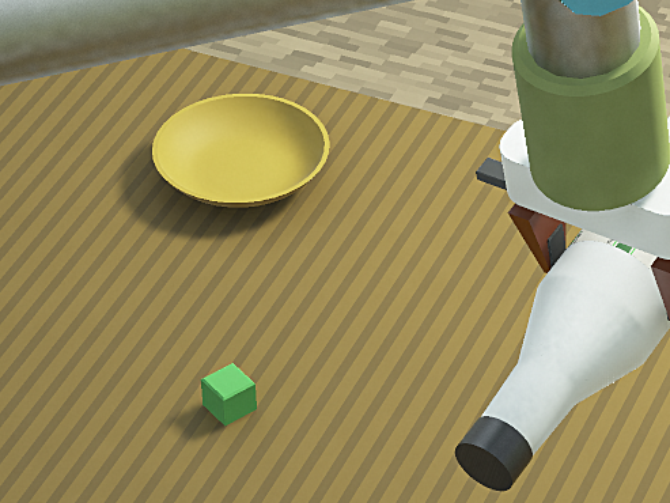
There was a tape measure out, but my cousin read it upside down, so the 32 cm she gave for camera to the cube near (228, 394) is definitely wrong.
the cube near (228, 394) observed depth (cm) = 133.4
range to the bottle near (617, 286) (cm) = 108.6
